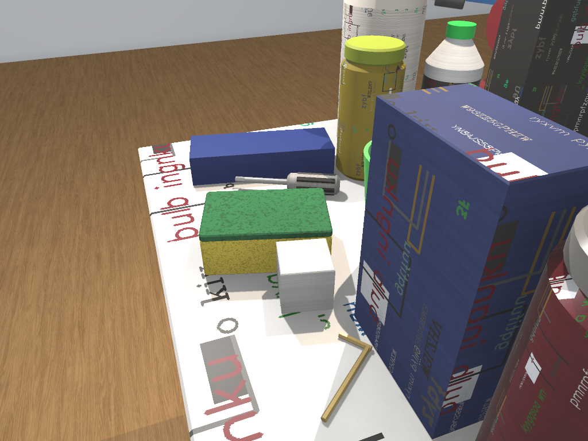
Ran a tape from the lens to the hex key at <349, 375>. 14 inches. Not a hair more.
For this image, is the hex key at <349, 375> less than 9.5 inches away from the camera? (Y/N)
N

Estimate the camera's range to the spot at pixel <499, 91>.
19 inches

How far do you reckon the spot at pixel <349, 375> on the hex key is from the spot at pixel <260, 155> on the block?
13.1 inches

